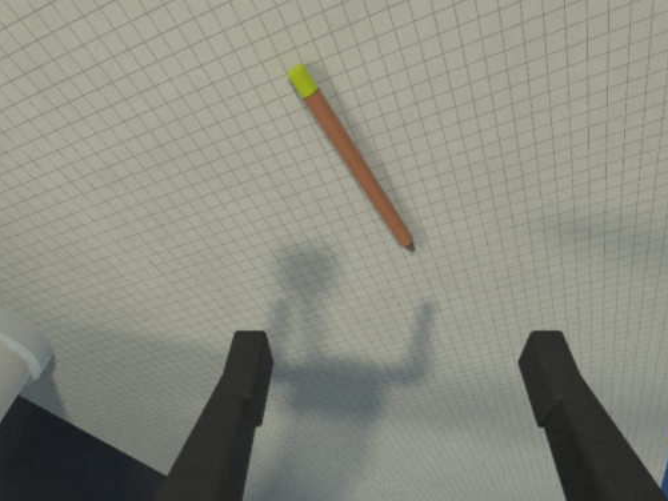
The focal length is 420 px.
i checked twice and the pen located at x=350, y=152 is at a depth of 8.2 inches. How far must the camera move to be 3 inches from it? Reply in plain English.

That would be 5.2 inches.

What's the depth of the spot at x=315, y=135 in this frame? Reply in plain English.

The camera is 8.4 inches from the spot at x=315, y=135.

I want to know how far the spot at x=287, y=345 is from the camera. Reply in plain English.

That's 13.1 inches.

